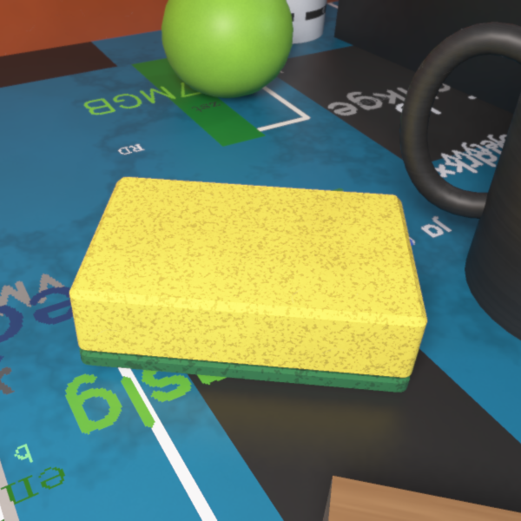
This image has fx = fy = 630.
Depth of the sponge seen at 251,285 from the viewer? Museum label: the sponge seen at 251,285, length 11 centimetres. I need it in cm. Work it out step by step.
True span ≈ 11.0 cm (from the question)
Endpoints: (80, 266), (421, 295)
Apparent span = √((421 - 80)² + (295 - 266)²) = 342 px
Distance from the camera = focal length · true span / apparent span = 630 · 11.0 / 342 = 20.3 cm
